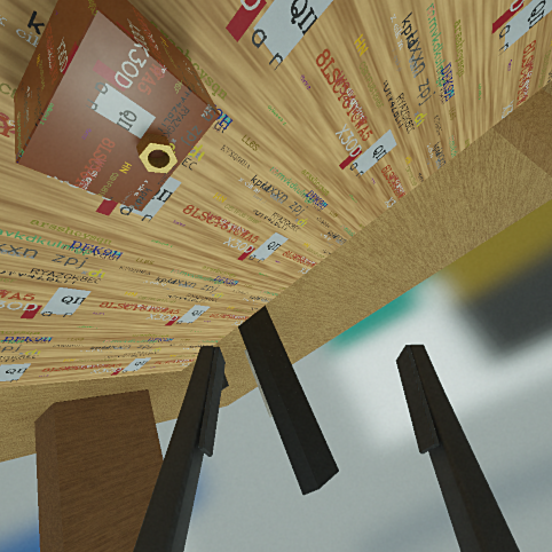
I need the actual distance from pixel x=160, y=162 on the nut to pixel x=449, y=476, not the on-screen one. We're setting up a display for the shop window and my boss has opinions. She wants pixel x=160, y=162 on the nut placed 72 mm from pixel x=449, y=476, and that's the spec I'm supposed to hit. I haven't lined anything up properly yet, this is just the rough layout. About 219 mm.
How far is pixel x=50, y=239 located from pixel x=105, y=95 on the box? approx 200 mm
